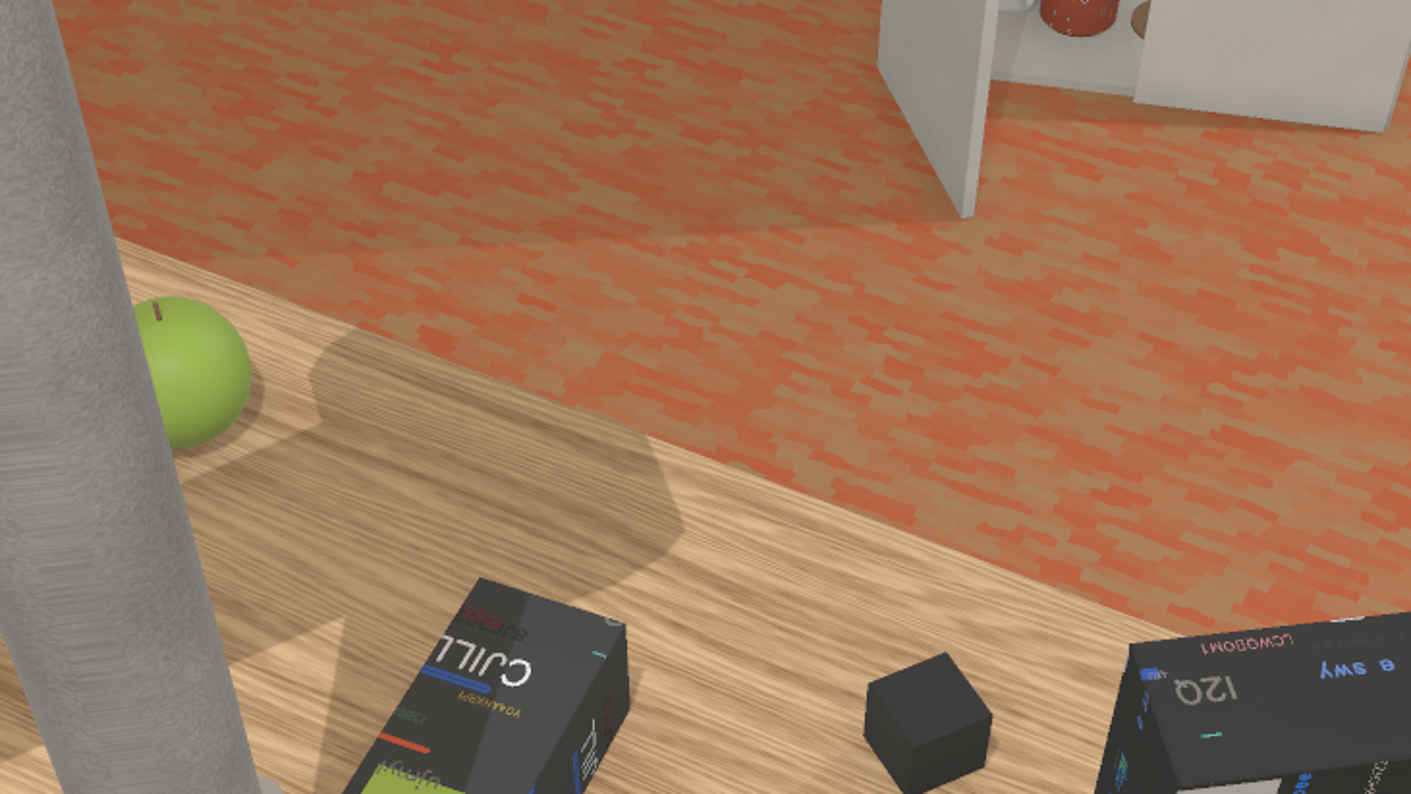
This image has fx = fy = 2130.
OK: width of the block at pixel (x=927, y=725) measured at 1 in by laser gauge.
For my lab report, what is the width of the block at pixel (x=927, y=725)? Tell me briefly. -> 1 in
